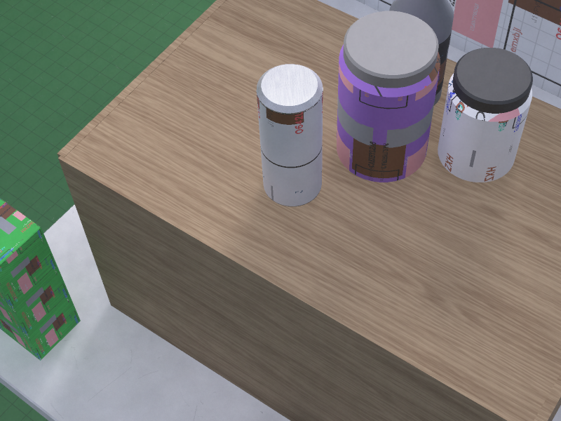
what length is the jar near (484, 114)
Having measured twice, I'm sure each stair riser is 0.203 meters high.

0.121 meters.

